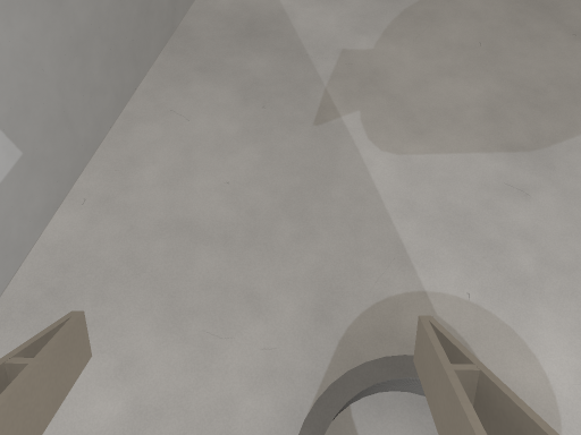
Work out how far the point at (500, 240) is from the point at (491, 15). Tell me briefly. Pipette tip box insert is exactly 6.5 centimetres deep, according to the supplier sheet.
Around 20.4 centimetres, point to point.
